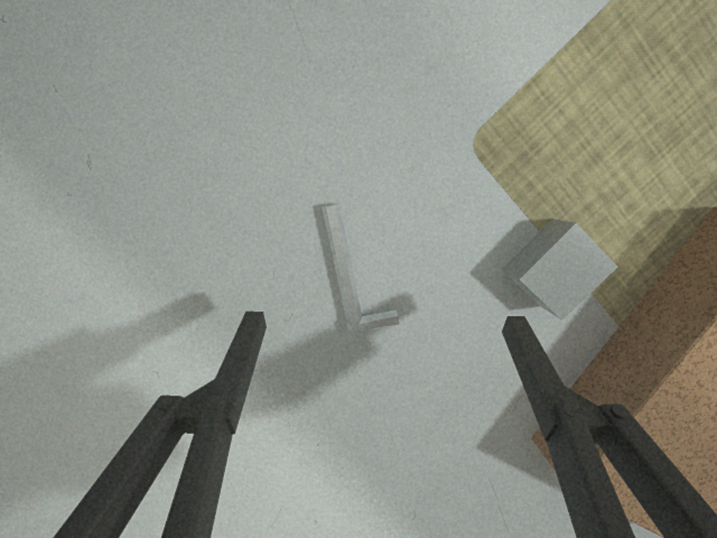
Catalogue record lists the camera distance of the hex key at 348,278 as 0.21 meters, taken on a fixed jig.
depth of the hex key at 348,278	0.21 meters.
